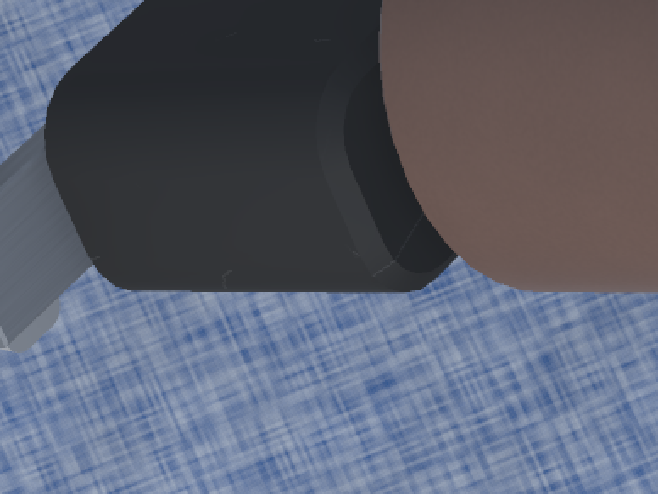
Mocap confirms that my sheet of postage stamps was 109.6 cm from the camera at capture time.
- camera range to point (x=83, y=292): 131.2 cm
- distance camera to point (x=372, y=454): 129.9 cm
